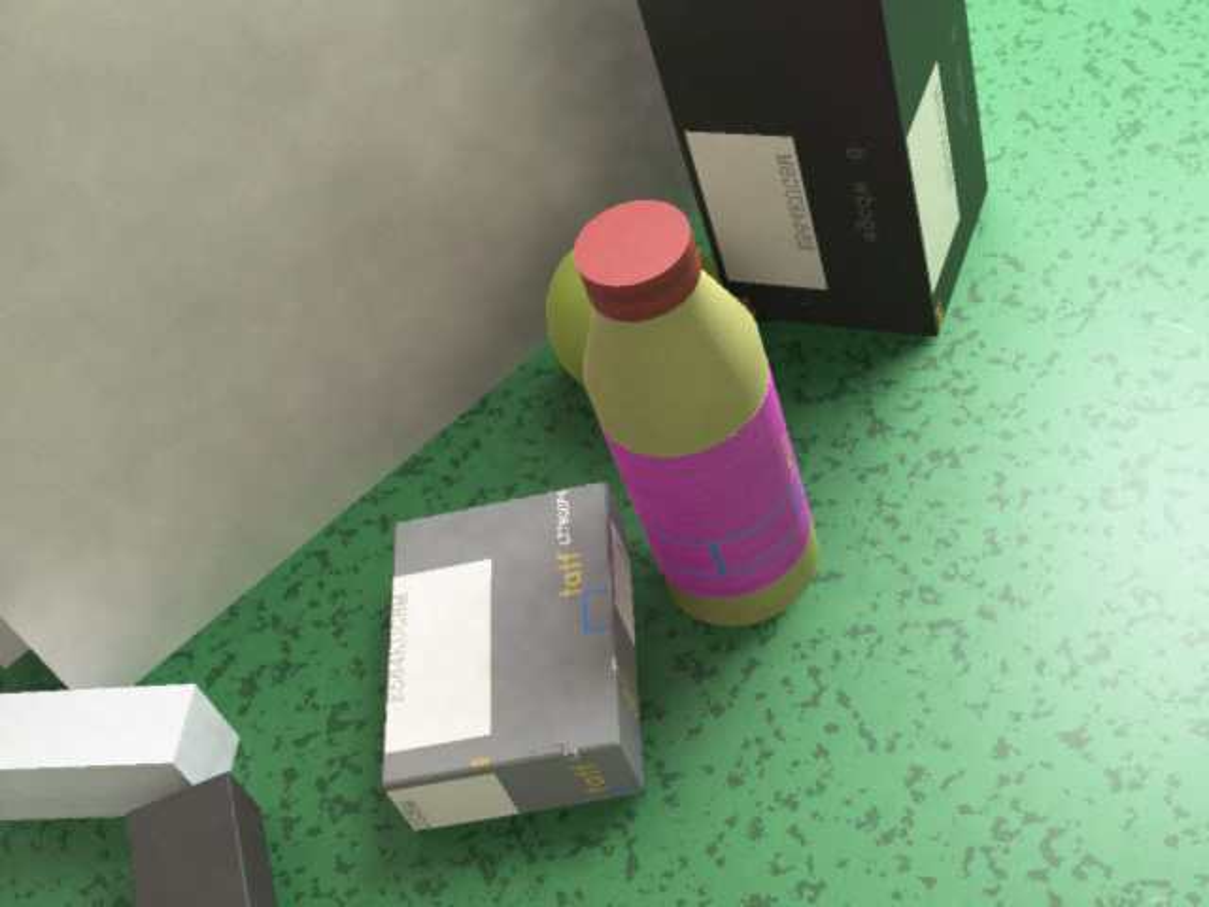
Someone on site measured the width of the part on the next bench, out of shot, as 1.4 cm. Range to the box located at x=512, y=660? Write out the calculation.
True size ≈ 7.2 cm
Endpoints: (388, 663), (633, 648)
Size in pixels = √((633 − 388)² + (663 − 648)²) = 245 px
Focal length ≈ 1710 px
Distance = focal length × true size / size in pixels = 1710 × 7.2 / 245 = 50.3 cm
